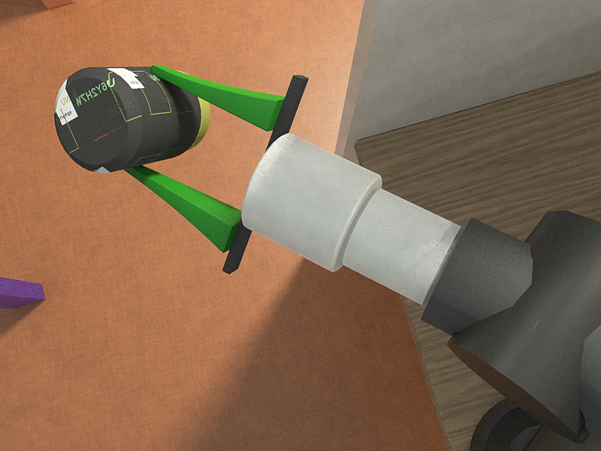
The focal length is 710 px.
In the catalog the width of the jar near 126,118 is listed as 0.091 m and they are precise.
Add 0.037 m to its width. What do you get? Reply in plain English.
That would be 0.128 m.

